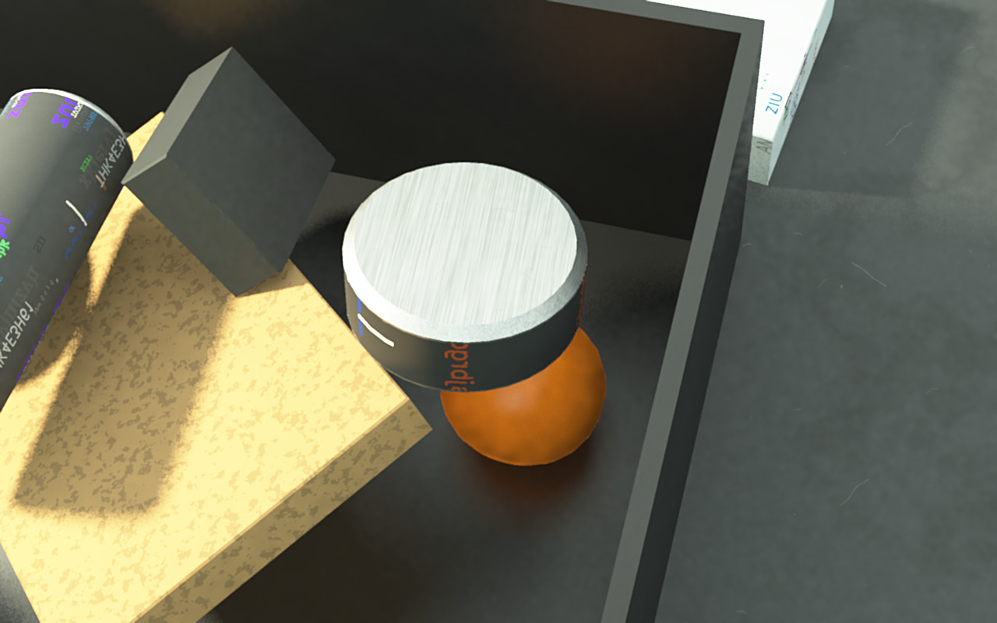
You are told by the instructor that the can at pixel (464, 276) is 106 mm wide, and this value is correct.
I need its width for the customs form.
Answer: The width across the can at pixel (464, 276) works out to 106 mm.
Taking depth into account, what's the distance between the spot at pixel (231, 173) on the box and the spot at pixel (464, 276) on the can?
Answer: Measured point to point, the spot at pixel (231, 173) on the box and the spot at pixel (464, 276) on the can are 137 mm apart.
